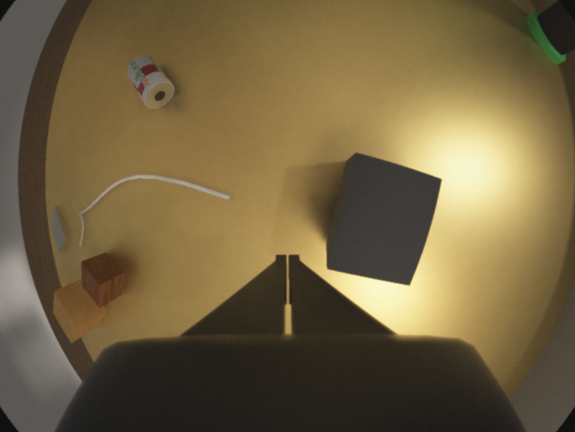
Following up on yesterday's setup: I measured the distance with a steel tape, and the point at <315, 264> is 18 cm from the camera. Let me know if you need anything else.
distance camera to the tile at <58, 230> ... 25 cm.
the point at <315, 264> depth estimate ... 18 cm.
